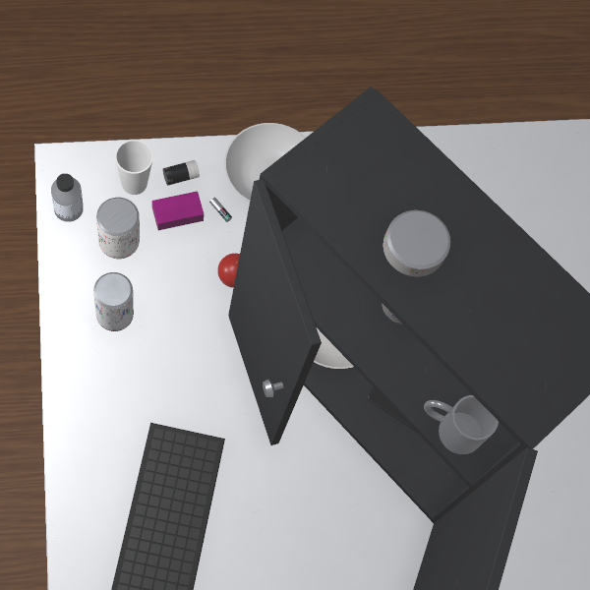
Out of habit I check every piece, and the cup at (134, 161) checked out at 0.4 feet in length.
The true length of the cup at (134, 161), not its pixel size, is 0.4 feet.
